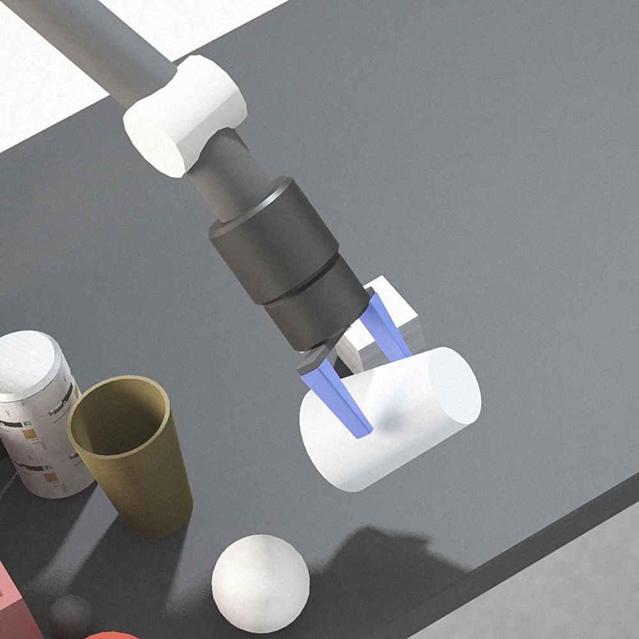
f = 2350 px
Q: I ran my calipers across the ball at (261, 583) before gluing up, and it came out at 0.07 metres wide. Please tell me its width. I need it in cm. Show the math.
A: True span ≈ 7.0 cm (your figure)
So the width is 7.0 cm.
